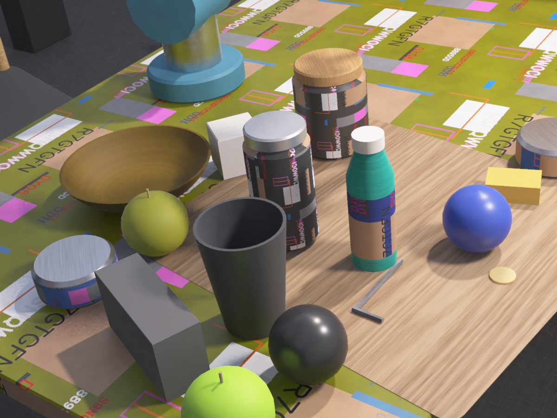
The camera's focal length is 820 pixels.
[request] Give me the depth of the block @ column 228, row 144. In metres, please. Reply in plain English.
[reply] Looks like 0.958 meters.
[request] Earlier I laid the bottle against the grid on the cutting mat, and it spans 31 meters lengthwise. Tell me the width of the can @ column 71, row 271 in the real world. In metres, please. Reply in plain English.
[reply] I'd say 0.083 meters.
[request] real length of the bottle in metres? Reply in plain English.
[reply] About 0.148 meters, going by the photo. Is 31 meters a typo?
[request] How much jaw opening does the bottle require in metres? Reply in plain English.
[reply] Somewhere near 0.044 meters.
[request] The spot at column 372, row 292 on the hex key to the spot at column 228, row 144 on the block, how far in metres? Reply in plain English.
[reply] That's roughly 0.279 meters.
